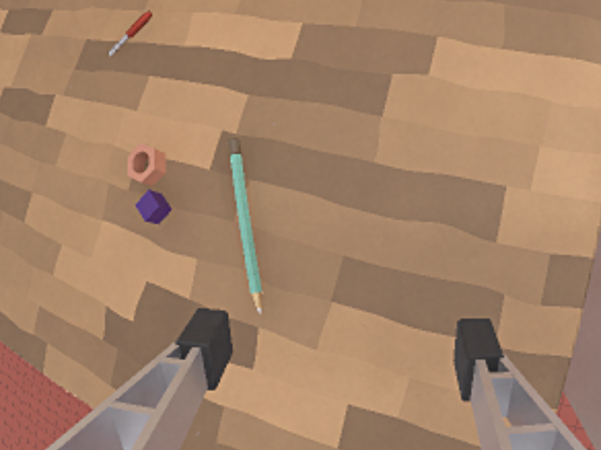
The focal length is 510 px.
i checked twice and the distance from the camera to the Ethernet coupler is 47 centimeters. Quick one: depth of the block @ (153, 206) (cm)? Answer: 42.6 cm
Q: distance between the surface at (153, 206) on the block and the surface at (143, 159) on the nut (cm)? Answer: 5.7 cm
